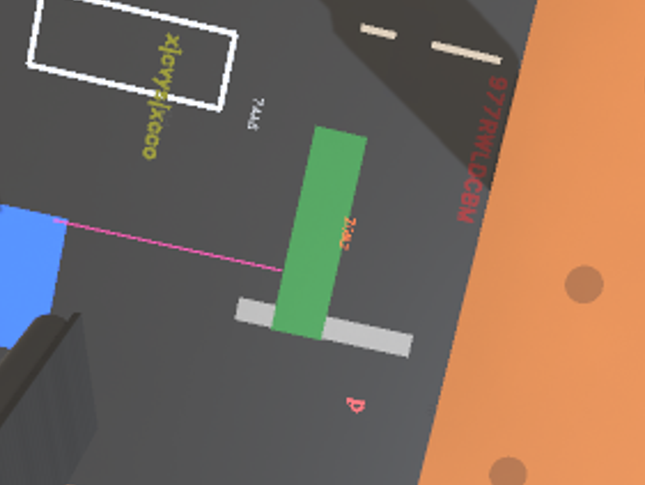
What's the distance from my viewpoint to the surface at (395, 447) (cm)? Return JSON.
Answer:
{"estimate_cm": 18.6}
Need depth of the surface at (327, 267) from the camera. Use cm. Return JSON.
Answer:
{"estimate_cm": 17.9}
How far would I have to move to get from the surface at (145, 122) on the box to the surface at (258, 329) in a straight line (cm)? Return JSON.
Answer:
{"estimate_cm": 4.6}
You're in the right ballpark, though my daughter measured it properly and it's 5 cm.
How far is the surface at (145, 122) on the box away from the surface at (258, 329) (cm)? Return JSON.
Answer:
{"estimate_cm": 5}
